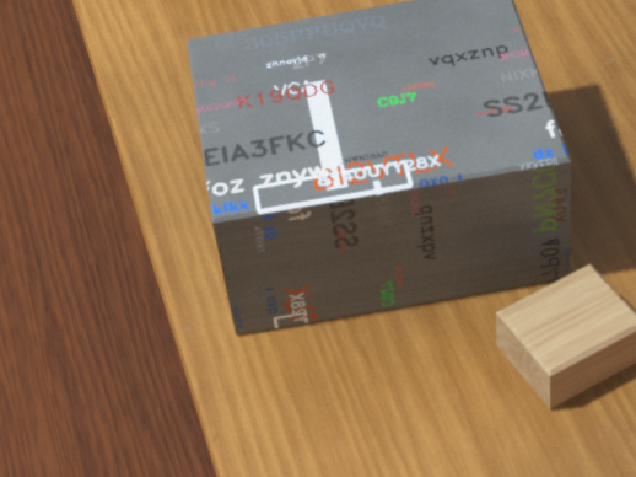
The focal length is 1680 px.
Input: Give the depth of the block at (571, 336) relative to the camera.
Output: 383 millimetres
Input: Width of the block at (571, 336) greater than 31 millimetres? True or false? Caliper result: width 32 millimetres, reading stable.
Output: True
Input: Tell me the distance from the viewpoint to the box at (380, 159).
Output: 417 millimetres
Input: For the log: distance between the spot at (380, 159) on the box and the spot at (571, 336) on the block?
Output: 64 millimetres
